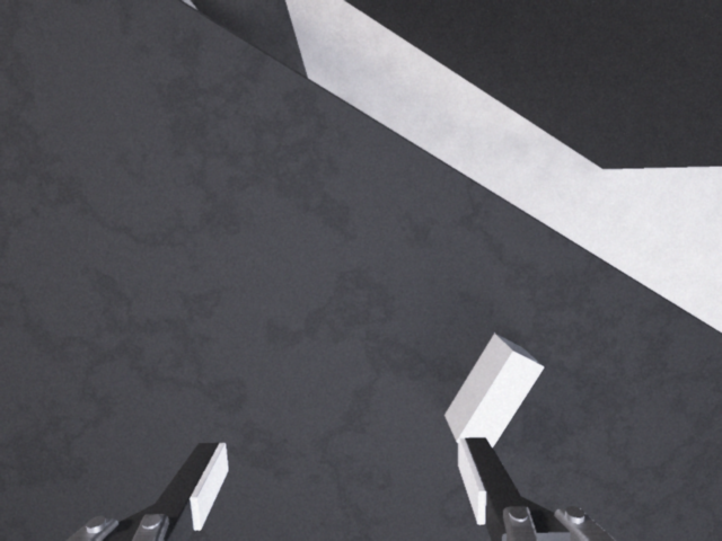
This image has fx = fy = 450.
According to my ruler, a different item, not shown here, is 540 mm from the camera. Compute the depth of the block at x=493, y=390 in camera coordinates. About 399 mm.
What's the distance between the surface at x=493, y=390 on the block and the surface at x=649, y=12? About 583 mm.
